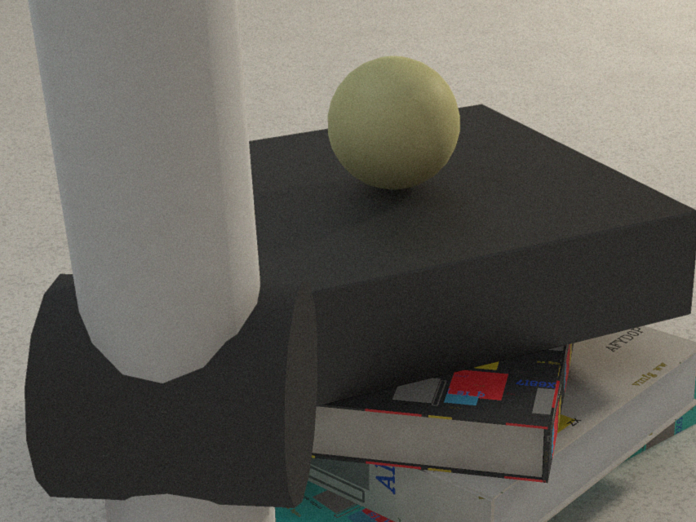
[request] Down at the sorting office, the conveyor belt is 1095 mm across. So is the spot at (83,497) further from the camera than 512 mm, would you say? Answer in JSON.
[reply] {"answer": false}
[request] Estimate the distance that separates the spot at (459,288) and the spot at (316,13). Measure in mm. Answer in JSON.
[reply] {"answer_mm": 994}
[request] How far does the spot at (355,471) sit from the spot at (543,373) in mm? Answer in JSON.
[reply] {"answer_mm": 84}
